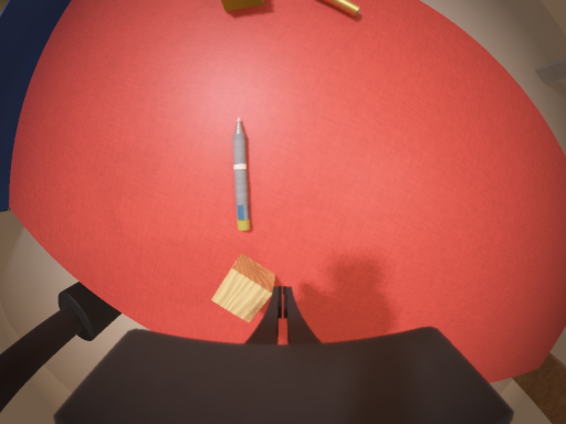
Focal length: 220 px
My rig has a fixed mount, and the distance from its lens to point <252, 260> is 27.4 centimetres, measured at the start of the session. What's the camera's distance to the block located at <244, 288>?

about 22.7 centimetres

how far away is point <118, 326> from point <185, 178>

about 246.1 centimetres

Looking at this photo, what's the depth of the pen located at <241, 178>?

about 24.5 centimetres

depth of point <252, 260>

27.4 centimetres

